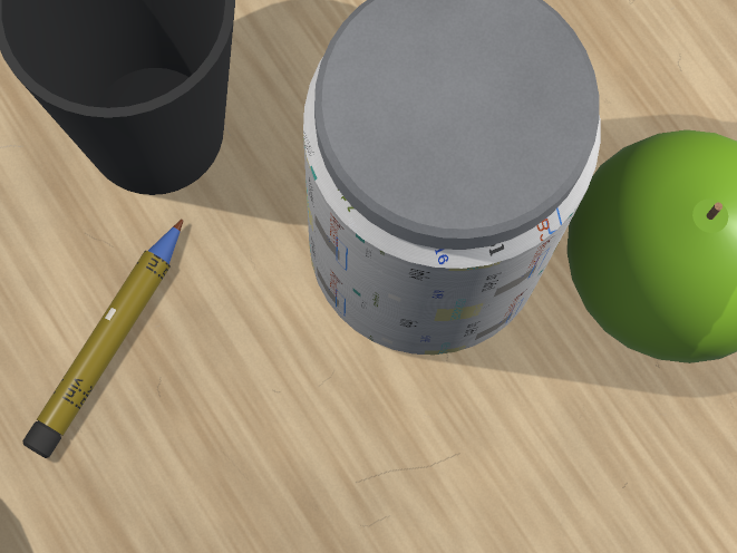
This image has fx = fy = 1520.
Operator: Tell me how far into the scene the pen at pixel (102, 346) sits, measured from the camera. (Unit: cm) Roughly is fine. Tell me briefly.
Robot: Somewhere near 52 centimeters.
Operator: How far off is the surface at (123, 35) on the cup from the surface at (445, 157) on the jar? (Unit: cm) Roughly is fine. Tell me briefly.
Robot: roughly 17 centimeters
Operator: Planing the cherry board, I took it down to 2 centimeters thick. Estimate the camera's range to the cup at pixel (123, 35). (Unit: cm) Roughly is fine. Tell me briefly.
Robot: The camera is 53 centimeters from the cup at pixel (123, 35).
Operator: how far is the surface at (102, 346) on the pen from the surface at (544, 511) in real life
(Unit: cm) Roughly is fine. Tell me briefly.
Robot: About 16 centimeters.
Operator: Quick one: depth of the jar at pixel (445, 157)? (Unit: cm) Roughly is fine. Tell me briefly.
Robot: Around 40 centimeters.
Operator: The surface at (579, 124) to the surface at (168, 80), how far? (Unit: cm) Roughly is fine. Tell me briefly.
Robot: That's roughly 20 centimeters.
